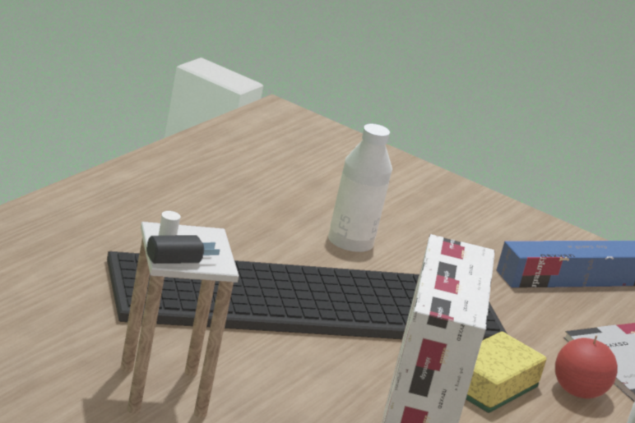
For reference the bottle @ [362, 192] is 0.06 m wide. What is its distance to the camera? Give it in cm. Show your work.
Actual span = 6.0 cm, as given
Edges: (339, 182), (386, 193)
Apparent span = √((386 − 339)² + (193 − 182)²) = 48 px
Focal length ≈ 1660 px
Distance = focal length × actual span ÷ apparent span = 1660 × 6.0 ÷ 48 = 207.5 cm
